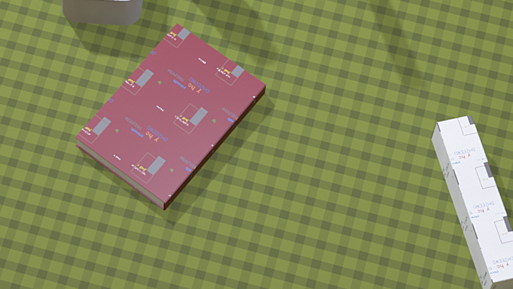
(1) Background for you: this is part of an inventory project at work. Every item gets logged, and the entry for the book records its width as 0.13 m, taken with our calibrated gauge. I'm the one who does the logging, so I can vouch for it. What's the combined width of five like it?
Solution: 0.65 m
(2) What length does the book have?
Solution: About 0.19 m
